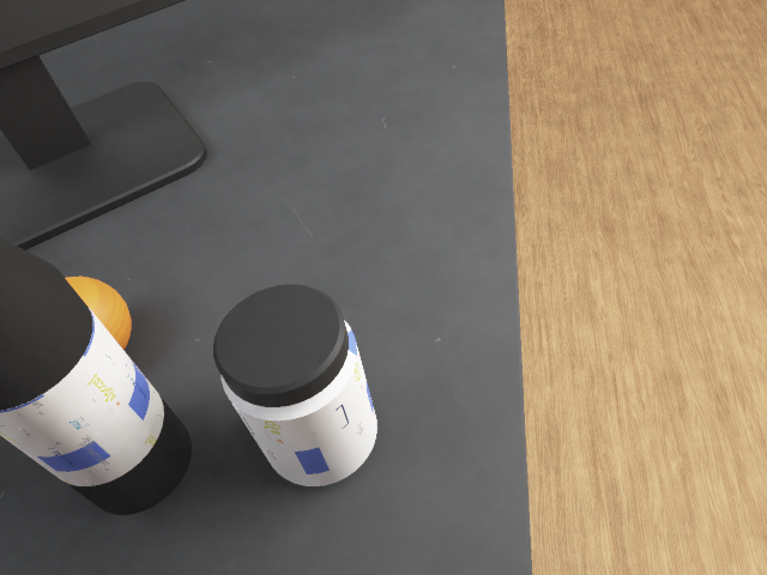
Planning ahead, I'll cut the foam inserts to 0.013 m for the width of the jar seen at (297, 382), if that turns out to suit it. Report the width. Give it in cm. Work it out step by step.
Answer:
Distance: about 26.2 cm
Edges: (240, 415), (358, 356)
Size in the image = sqrt((358 - 240)^2 + (415 - 356)^2) = 132 px
Focal length: about 590 px
Actual size = distance * size in the image / focal length = 26.2 * 132 / 590 = 5.9 cm
